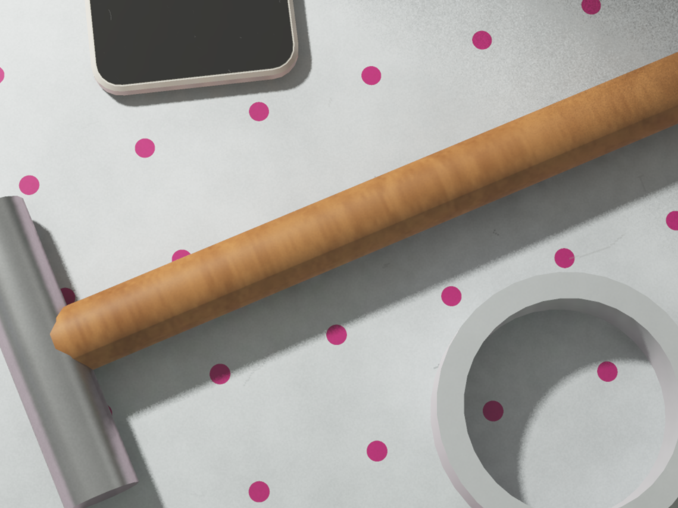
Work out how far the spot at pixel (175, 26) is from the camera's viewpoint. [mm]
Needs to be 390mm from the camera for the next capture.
594mm
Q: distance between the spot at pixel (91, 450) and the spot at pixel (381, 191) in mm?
135mm
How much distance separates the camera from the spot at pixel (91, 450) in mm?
543mm
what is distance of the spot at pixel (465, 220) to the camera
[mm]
591mm
